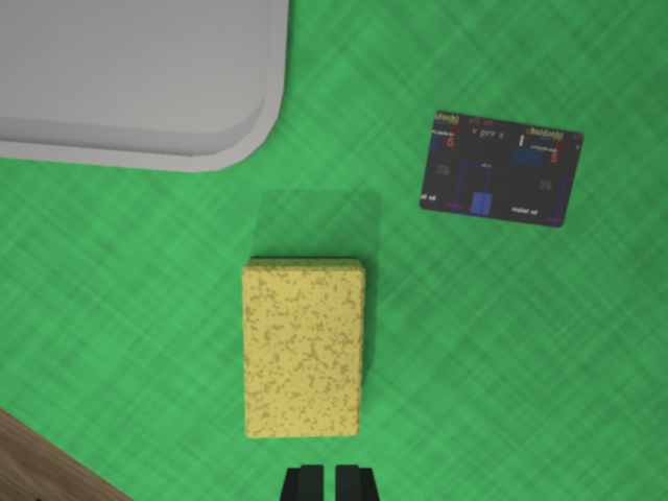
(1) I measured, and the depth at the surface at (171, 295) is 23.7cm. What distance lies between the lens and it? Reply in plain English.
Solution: The surface at (171, 295) has a depth from the camera of 23.7cm.
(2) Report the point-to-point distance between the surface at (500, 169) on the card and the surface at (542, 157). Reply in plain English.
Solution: The surface at (500, 169) on the card and the surface at (542, 157) are 2.4cm apart.
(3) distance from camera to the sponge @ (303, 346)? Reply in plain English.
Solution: Relative to the camera, the sponge @ (303, 346) sits at a depth of 21.8cm.
